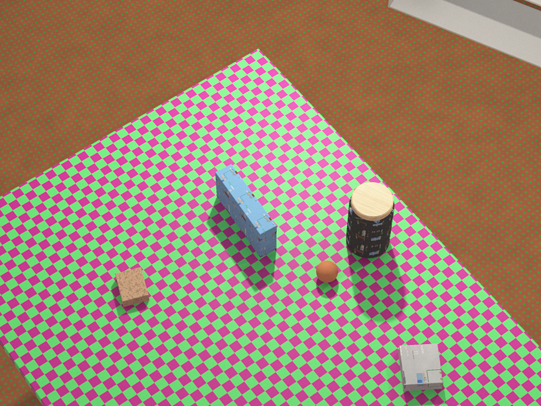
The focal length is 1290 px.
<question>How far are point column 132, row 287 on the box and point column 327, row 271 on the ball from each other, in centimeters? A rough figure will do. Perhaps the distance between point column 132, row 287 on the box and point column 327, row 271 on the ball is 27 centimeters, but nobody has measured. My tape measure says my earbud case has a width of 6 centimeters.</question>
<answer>37</answer>
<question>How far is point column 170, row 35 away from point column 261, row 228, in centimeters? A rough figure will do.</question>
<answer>141</answer>
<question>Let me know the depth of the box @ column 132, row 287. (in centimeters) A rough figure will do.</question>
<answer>247</answer>
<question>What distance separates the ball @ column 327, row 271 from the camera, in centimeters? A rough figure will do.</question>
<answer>247</answer>
